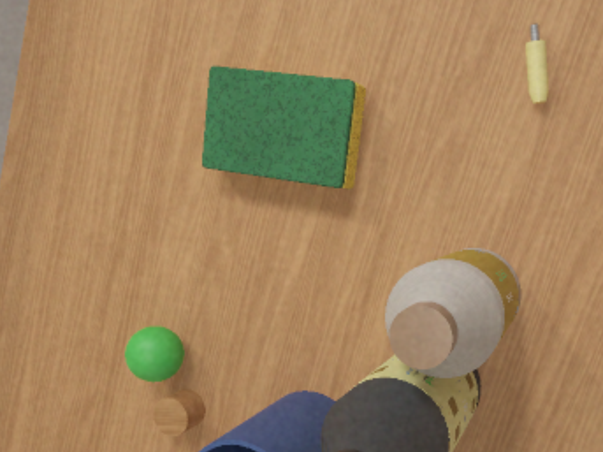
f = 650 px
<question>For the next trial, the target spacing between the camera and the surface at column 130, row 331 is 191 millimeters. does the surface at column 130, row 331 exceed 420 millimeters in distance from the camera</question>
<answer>Yep</answer>
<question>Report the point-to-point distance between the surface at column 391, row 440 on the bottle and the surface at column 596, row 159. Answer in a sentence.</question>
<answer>The segment joining the surface at column 391, row 440 on the bottle and the surface at column 596, row 159 has a length of 221 millimeters.</answer>
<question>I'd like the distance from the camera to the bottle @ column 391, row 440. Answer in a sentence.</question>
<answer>Along the camera's viewing axis, the bottle @ column 391, row 440 is 299 millimeters out.</answer>
